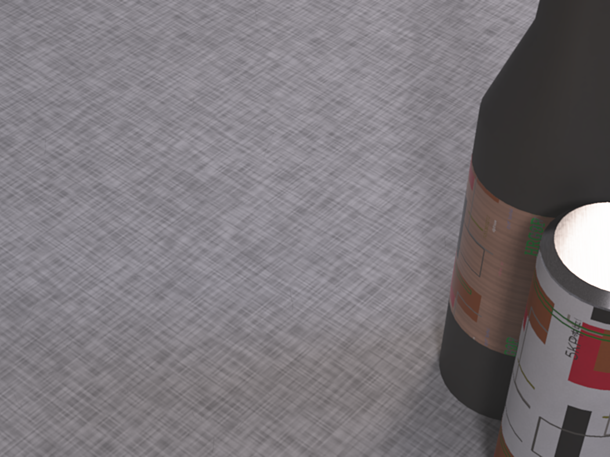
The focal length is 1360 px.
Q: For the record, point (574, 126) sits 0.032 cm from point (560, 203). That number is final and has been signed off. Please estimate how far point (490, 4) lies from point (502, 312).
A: 0.324 meters
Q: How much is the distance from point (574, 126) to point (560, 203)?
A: It looks closer to 0.032 meters, so I'd double-check that 0.032 cm.
